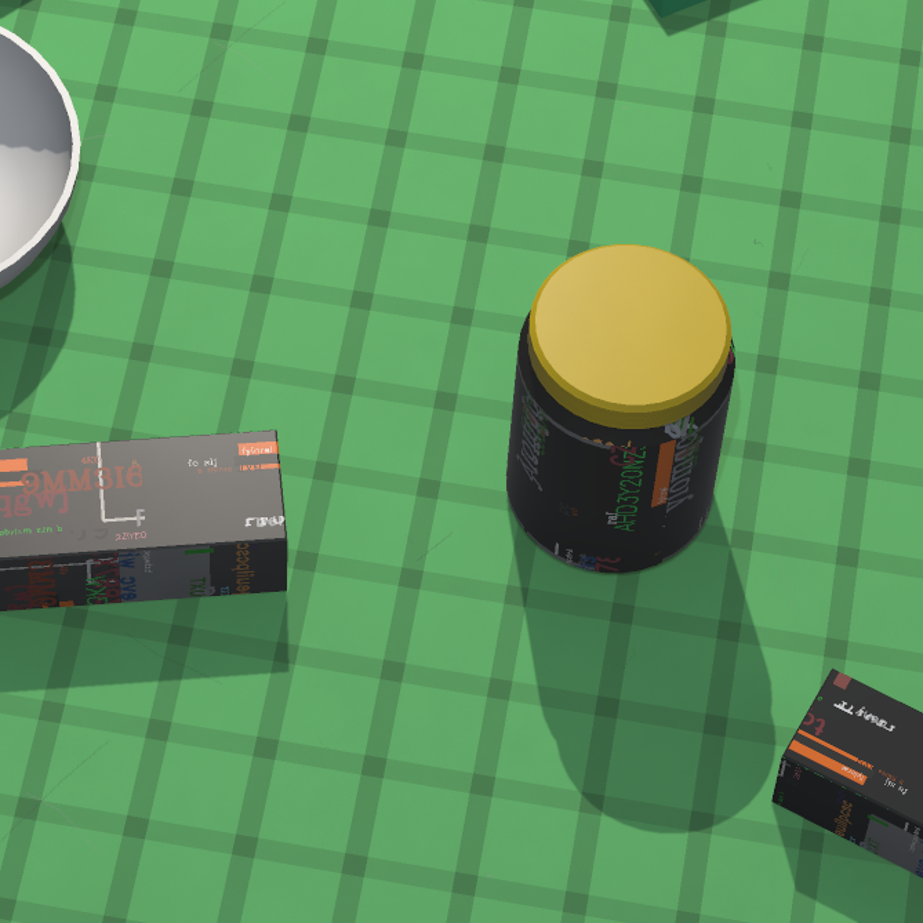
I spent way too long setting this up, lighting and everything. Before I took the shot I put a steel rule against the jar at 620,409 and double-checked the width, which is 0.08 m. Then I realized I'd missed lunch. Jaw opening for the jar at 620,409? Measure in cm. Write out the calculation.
Physical size = 8.0 cm (given)
So the width is 8.0 cm.
